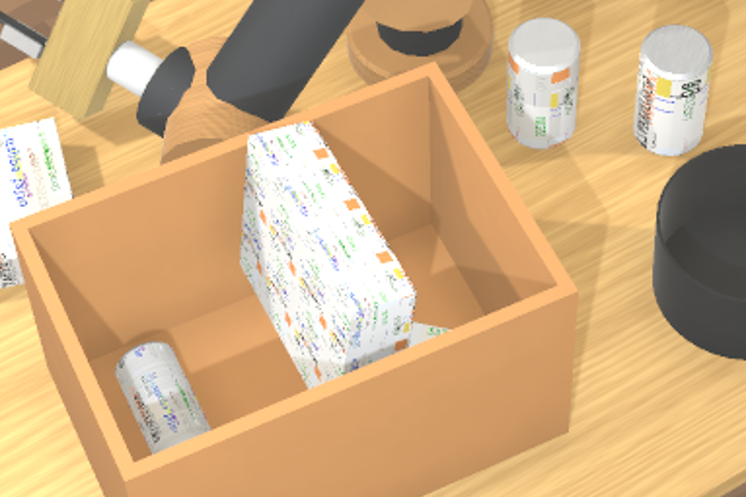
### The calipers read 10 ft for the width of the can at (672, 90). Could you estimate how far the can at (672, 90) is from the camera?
6.8 ft

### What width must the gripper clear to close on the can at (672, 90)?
It looks closer to 0.2 ft, so I'd double-check that 10 ft.

